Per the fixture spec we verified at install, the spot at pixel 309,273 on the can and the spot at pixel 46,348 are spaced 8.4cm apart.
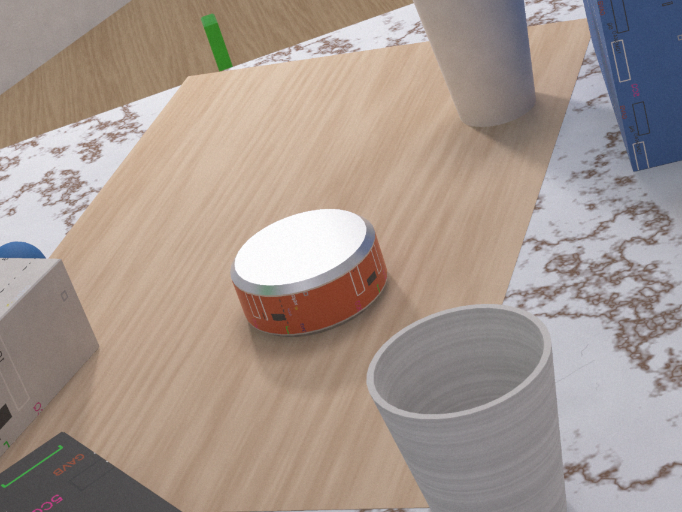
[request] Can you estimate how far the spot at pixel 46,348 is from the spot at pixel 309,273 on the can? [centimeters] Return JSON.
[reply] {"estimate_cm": 8.4}
